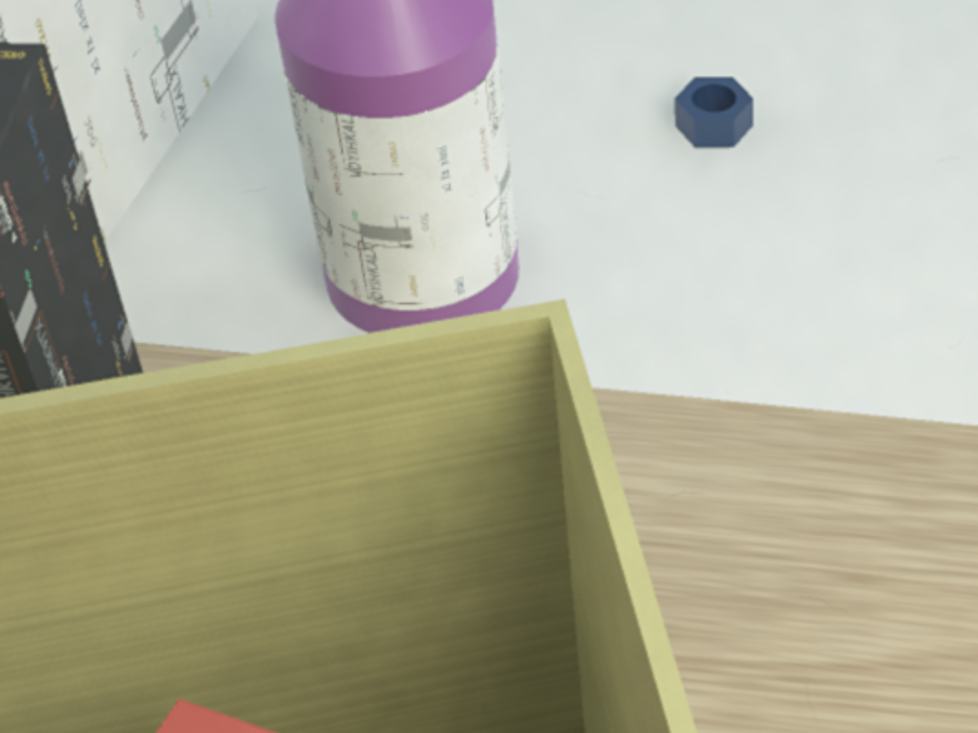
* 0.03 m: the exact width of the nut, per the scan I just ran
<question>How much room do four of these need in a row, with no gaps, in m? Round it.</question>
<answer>It works out to 0.12 m.</answer>
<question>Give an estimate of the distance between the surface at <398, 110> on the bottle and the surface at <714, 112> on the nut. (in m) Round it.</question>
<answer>0.19 m</answer>
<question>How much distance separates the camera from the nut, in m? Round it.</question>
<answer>The depth is 0.83 m.</answer>
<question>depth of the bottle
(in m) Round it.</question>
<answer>0.66 m from the camera.</answer>
